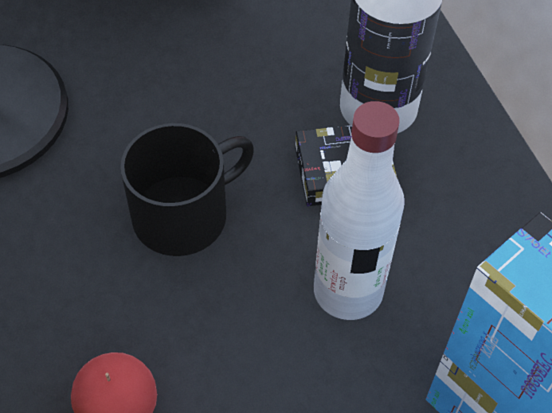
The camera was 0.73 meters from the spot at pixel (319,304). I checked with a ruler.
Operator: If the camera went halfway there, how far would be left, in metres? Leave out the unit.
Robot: 0.365
